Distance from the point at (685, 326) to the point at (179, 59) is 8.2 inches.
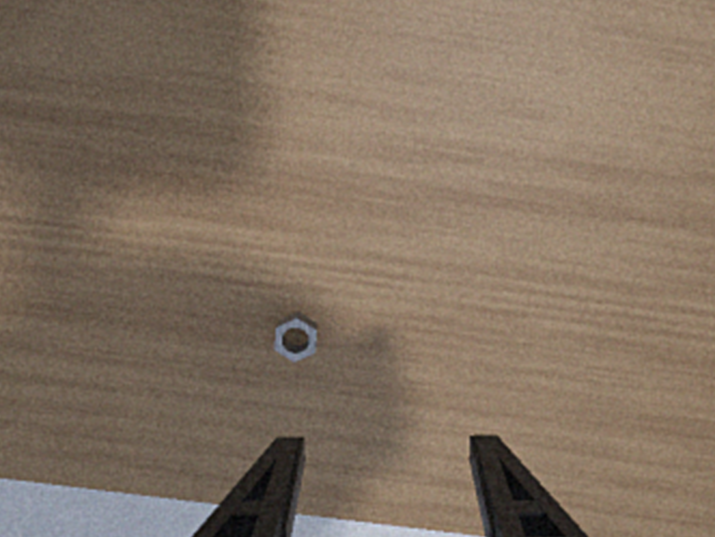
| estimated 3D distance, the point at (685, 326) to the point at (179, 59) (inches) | 8.2 |
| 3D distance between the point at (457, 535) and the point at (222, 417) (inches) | 4.2 |
